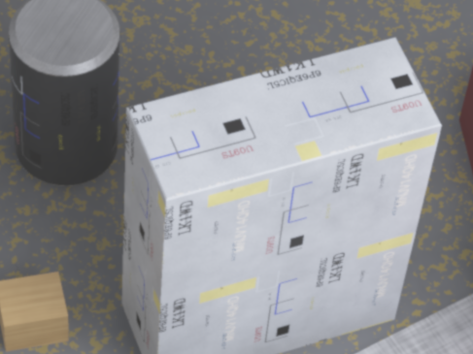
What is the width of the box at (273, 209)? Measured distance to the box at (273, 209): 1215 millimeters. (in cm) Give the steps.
Distance ≈ 121.5 cm, as given
Edge pixels: (124, 253), (429, 173)
Apparent size = √((429 - 124)² + (253 - 173)²) = 315 px
Focal length ≈ 2040 px
Real size = distance × apparent size / focal length = 121.5 × 315 / 2040 = 18.8 cm
